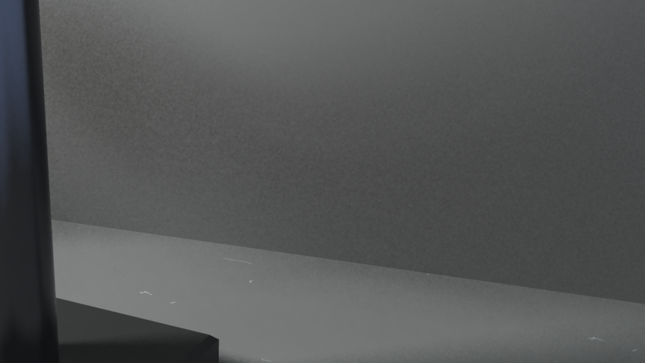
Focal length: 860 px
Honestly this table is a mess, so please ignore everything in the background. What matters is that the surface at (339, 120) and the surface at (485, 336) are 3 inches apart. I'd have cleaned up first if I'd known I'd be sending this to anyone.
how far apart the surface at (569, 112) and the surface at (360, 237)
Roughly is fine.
I get 3 inches.
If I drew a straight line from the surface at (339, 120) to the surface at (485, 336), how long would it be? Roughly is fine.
The answer is 3 inches.
